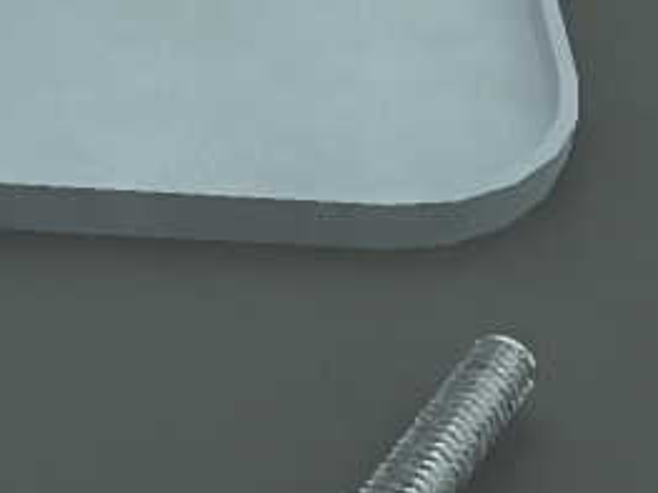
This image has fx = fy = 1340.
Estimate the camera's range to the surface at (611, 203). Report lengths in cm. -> 26.6 cm
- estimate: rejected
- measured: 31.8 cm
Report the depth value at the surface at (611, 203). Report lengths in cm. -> 31.8 cm
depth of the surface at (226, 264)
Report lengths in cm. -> 29.1 cm
